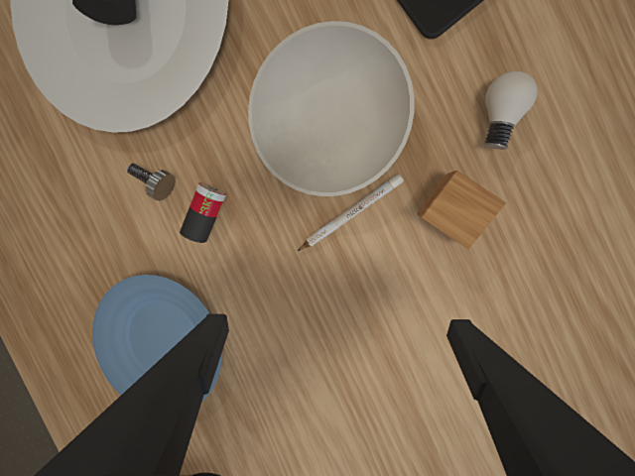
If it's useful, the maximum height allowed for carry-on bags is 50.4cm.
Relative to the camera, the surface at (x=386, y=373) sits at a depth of 31cm.
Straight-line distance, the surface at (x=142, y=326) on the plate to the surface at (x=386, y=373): 25.3cm.
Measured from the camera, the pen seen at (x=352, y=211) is 28.9cm away.
